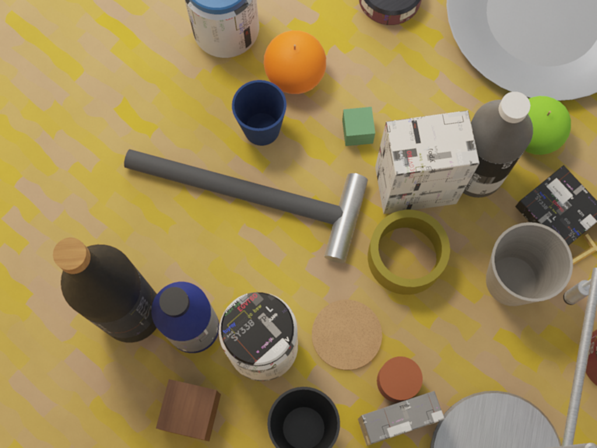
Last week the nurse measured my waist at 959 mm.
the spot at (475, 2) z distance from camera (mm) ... 1198
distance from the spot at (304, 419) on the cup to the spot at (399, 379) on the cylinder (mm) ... 124
